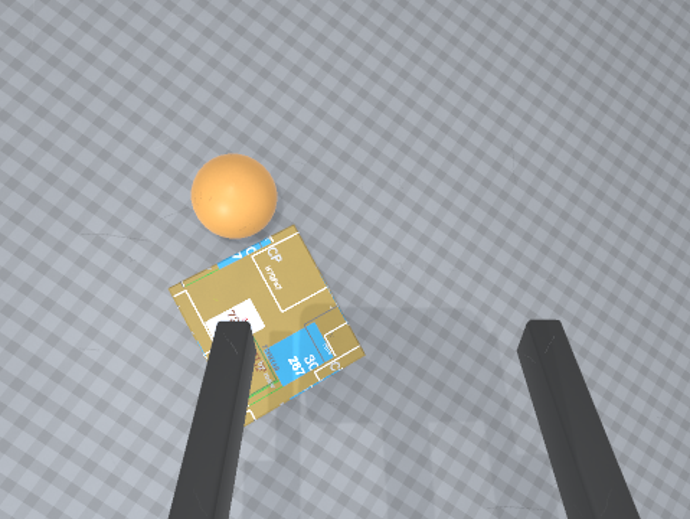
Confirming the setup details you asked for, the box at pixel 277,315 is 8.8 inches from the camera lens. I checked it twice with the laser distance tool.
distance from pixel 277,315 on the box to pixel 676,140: 10.4 inches.
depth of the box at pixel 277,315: 8.8 inches.
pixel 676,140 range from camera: 11.9 inches.
